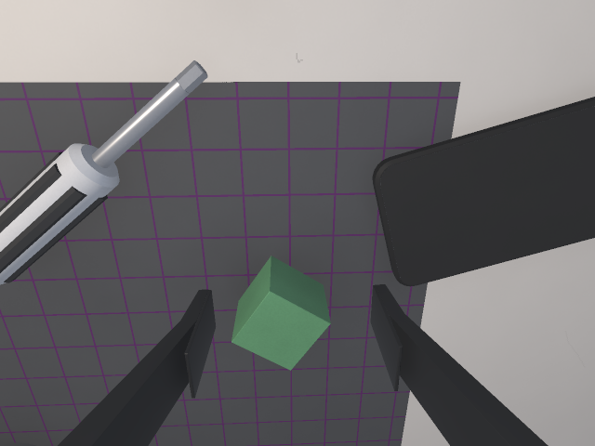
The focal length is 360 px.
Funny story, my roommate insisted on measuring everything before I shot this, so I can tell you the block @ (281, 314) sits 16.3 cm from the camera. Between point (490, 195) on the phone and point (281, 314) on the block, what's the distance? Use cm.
Between point (490, 195) on the phone and point (281, 314) on the block, the distance is 11.2 cm.
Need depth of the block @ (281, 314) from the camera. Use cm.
The block @ (281, 314) has a depth from the camera of 16.3 cm.
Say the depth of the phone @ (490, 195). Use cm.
The phone @ (490, 195) is at a depth of 17.2 cm.
